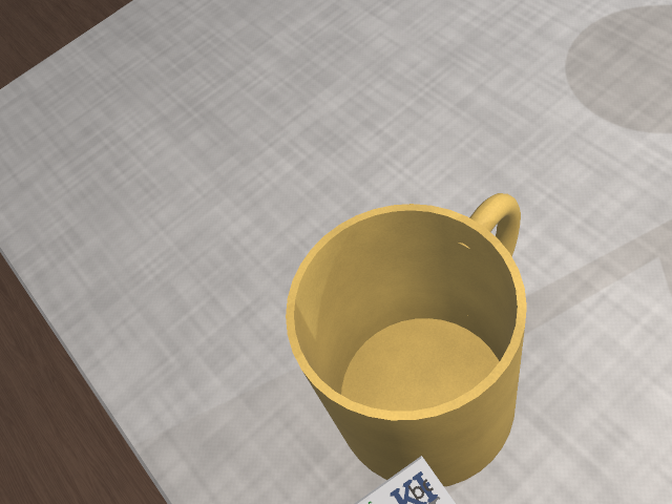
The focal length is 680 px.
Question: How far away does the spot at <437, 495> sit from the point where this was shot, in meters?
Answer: 0.206 m.

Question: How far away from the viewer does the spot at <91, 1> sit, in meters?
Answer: 2.118 m.

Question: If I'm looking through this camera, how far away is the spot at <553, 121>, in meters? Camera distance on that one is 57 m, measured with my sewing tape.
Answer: About 0.387 m, going by the photo. Is 57 m a typo?

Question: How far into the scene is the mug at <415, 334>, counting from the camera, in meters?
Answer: 0.331 m.

